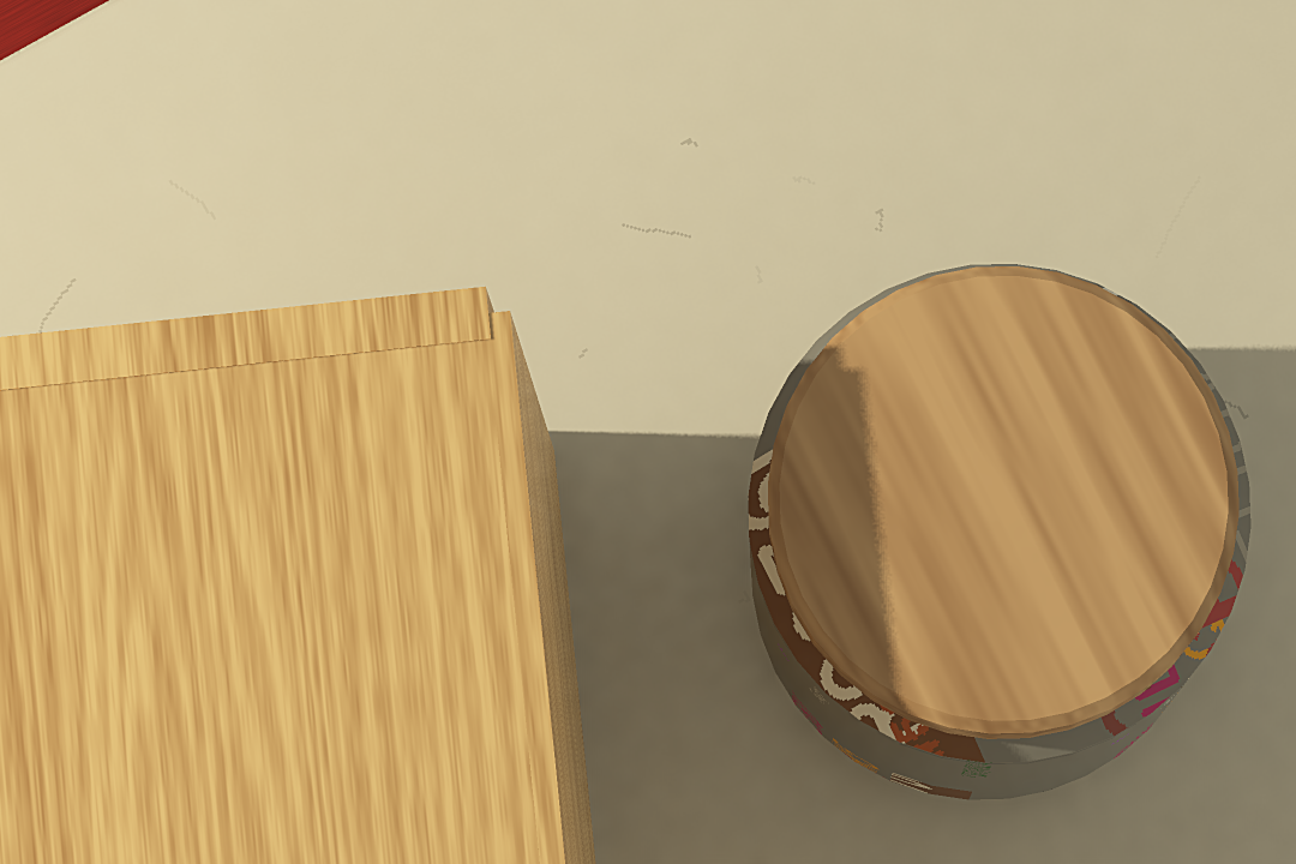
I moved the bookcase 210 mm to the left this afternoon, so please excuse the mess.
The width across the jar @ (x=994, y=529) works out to 86 mm.
